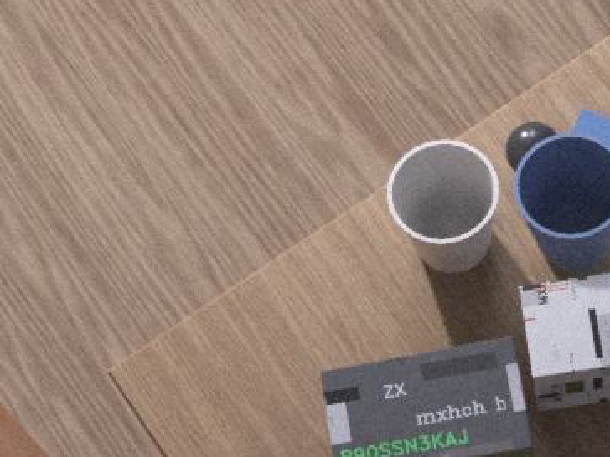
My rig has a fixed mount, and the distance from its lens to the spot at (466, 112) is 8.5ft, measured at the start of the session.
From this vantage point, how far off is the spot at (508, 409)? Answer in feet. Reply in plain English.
The depth is 5.5ft.

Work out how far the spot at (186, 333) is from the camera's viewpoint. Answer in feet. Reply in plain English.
It's 5.9ft away.

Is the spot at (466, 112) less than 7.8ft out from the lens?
Nope

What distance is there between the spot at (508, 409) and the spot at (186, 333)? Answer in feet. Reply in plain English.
0.9ft

